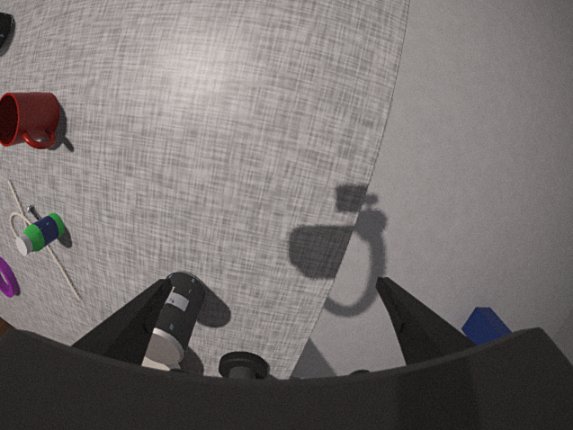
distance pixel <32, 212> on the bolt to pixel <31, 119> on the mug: 0.188 metres
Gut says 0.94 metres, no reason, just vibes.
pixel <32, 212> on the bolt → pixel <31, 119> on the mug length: 0.188 metres
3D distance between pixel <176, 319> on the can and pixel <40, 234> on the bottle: 0.254 metres
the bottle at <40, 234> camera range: 0.255 metres
